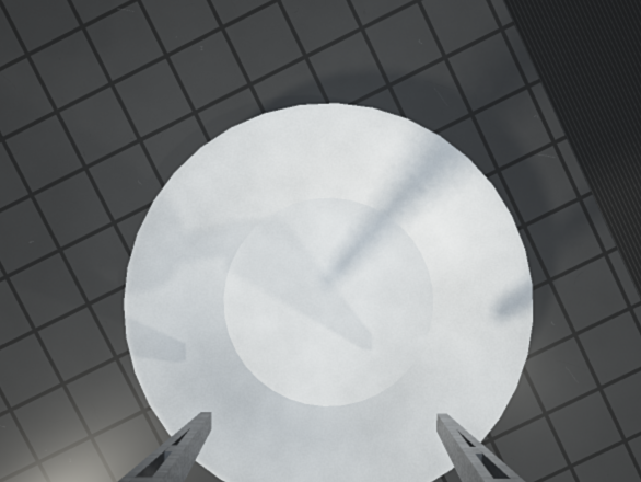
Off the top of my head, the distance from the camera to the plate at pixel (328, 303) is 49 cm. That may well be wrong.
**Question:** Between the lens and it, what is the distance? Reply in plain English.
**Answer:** I'd estimate 17.5 cm.

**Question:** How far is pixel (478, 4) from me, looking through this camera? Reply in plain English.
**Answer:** 17.2 cm, roughly.

